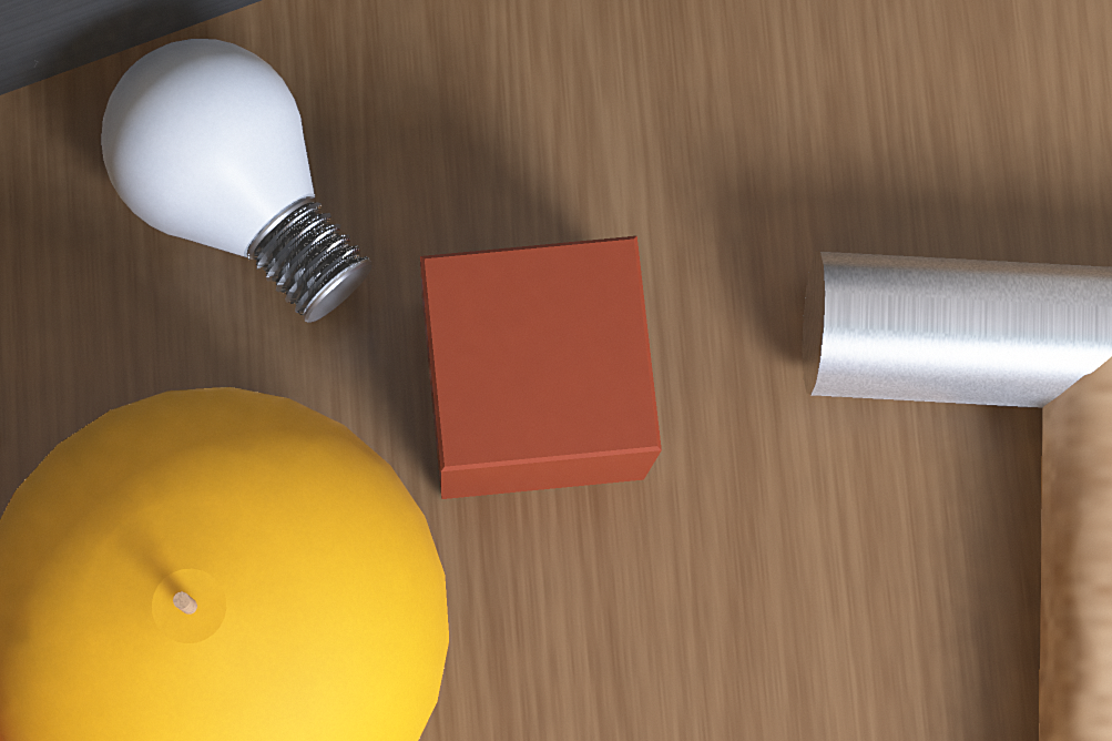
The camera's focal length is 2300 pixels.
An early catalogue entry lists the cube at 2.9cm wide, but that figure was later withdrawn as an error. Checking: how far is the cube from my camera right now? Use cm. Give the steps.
True span ≈ 3.8 cm
Endpoints: (430, 377), (650, 356)
Apparent span = sqrt((650 - 430)^2 + (377 - 356)^2) = 221 px
Distance = focal length * true span / apparent span = 2300 * 3.8 / 221 = 39.5 cm
